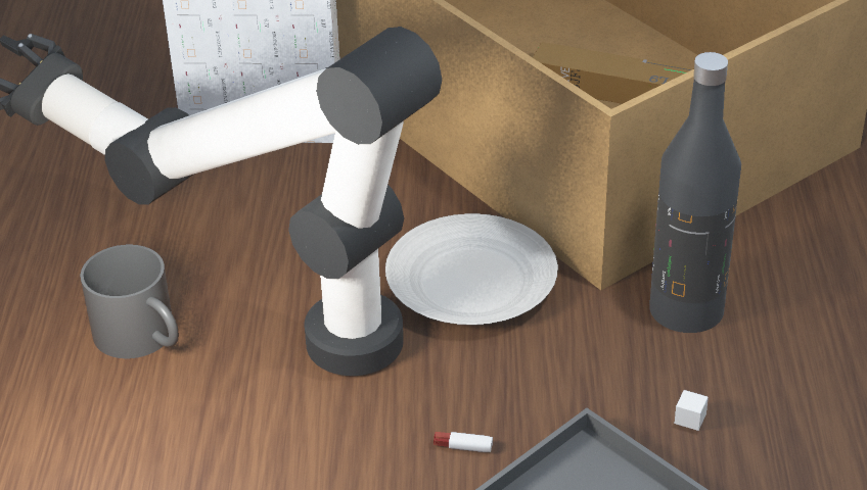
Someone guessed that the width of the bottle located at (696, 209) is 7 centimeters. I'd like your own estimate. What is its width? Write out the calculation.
Distance from the camera ≈ 160.3 cm
Opposite edges: (659, 188), (737, 196)
Size in the image = sqrt((737 - 659)^2 + (196 - 188)^2) = 78 px
Focal length ≈ 1680 px
Actual size = distance from the camera * size in the image / focal length = 160.3 * 78 / 1680 = 7.4 cm
